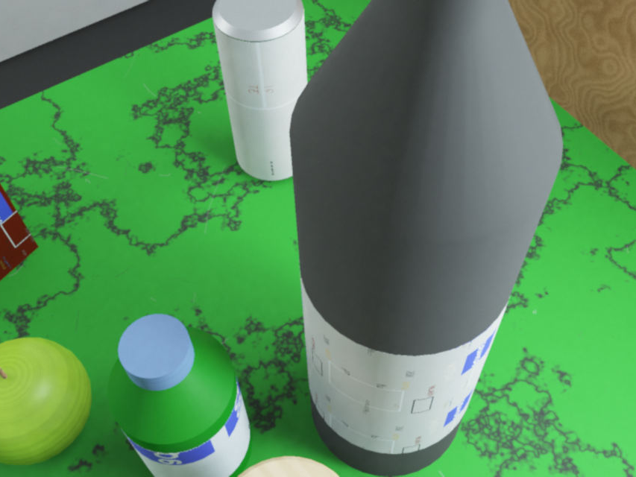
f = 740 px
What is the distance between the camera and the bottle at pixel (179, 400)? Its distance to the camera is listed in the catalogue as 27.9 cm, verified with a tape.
27.9 cm

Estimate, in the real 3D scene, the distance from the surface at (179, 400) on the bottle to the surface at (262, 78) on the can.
17.6 cm

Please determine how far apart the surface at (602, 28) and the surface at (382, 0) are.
29.9 cm

